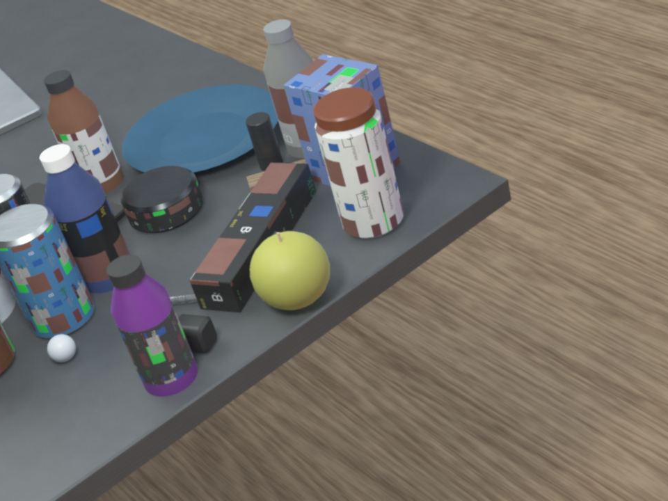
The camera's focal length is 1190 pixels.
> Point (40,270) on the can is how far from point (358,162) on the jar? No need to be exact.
32 centimetres
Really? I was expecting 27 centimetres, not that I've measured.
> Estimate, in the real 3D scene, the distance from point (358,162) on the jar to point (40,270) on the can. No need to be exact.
approx 32 centimetres
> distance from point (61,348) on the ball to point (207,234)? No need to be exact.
Estimated: 21 centimetres.
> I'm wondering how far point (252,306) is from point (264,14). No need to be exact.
Just about 221 centimetres.
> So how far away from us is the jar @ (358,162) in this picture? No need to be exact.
Maybe 114 centimetres.
